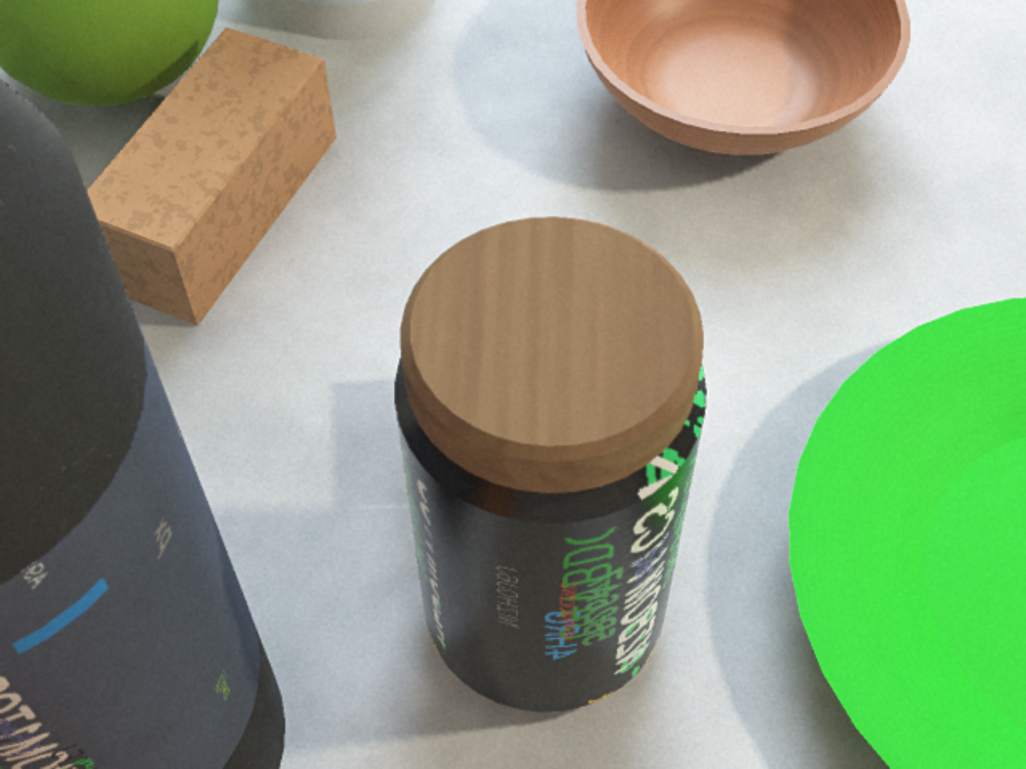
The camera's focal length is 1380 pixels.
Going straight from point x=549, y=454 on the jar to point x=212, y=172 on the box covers 19.2 cm.
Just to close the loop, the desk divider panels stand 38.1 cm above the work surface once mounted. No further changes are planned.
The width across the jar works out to 5.6 cm.
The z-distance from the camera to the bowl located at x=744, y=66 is 46 cm.
